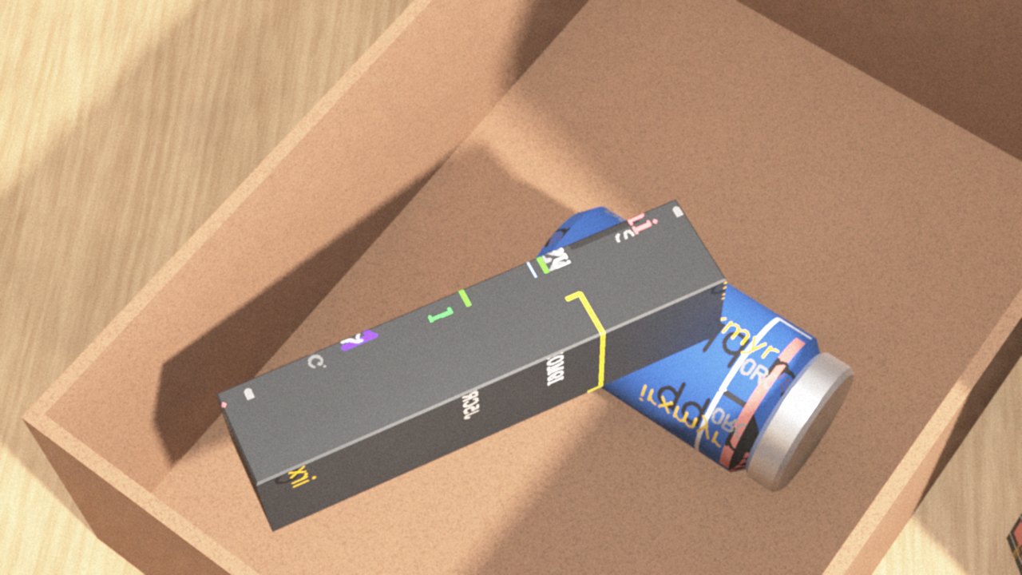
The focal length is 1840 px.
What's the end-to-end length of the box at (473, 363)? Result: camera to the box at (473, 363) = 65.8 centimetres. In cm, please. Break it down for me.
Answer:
Distance from the camera = 65.8 cm (your figure)
Endpoints: (242, 464), (711, 256)
Apparent size = √((711 − 242)² + (464 − 256)²) = 513 px
True size = distance from the camera × apparent size / focal length = 65.8 × 513 / 1840 = 18.3 cm
